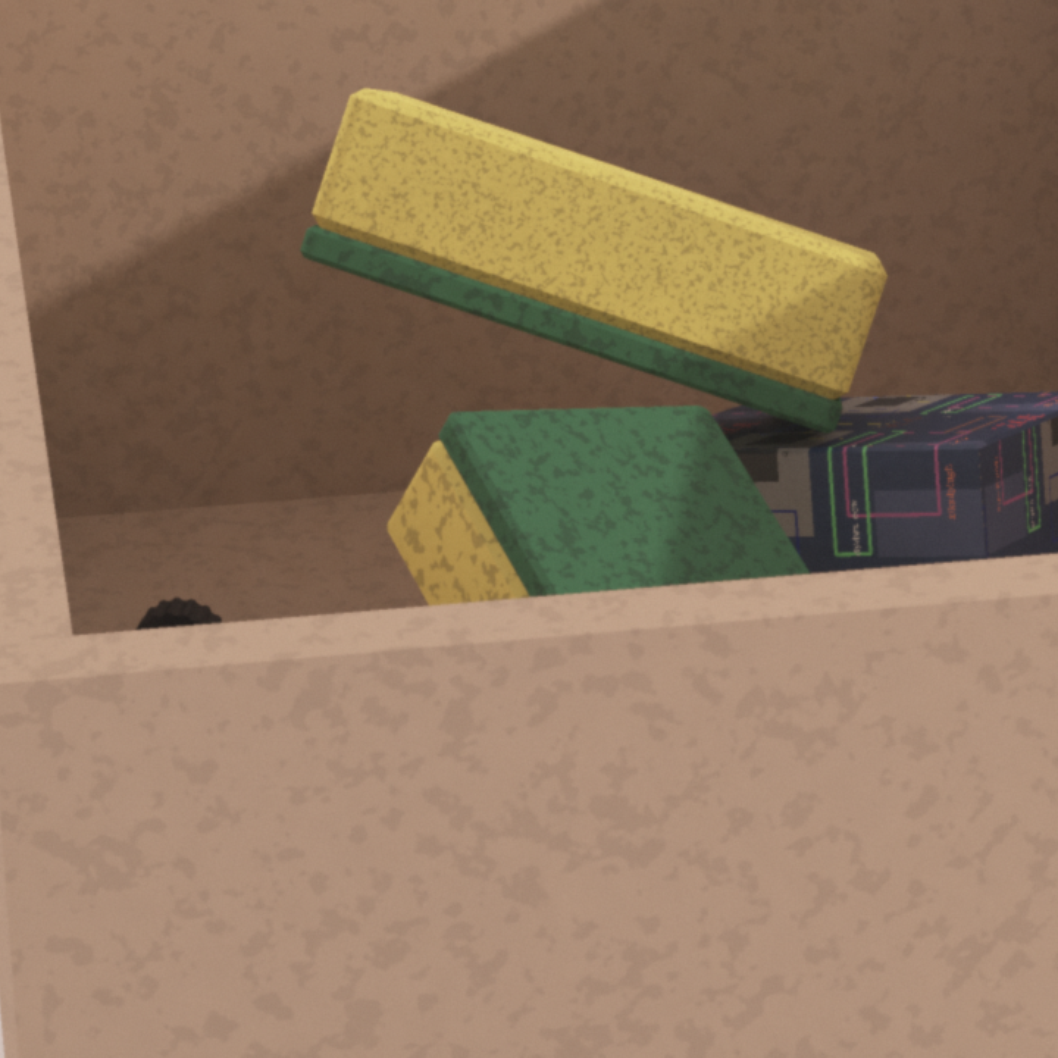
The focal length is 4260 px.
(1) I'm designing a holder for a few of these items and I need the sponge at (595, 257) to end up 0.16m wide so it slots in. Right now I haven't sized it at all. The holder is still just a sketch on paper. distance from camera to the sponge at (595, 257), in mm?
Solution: 754 mm
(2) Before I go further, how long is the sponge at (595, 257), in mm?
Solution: 100 mm
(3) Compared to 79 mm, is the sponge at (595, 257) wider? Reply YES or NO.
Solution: NO
